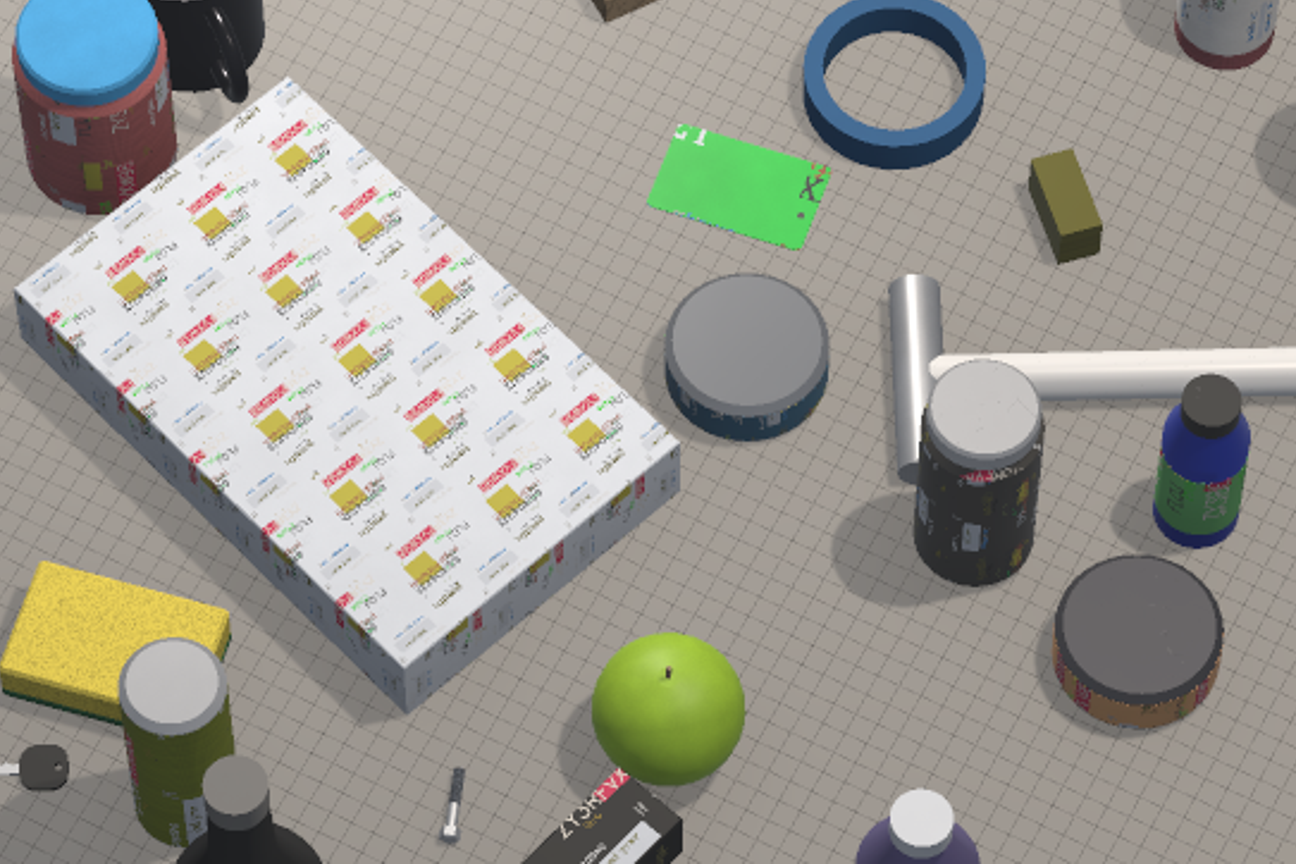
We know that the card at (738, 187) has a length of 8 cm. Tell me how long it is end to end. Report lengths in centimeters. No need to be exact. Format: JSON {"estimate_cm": 8}
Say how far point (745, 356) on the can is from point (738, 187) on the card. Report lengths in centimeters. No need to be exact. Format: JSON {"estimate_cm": 12}
